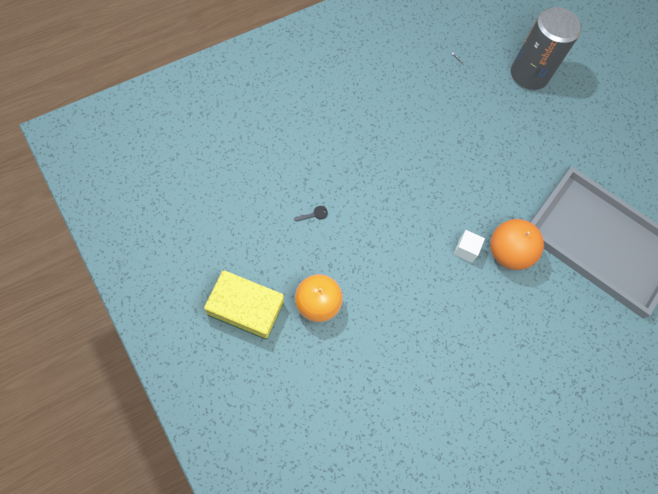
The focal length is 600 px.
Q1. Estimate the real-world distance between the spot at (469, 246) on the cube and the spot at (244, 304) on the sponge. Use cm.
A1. 32.1 centimetres

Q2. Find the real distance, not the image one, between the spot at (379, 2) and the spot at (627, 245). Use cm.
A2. 56.6 centimetres

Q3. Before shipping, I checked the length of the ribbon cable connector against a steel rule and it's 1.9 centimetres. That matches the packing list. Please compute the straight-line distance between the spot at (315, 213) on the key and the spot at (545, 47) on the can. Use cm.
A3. 42.2 centimetres

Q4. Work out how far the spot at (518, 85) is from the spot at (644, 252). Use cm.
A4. 32.8 centimetres

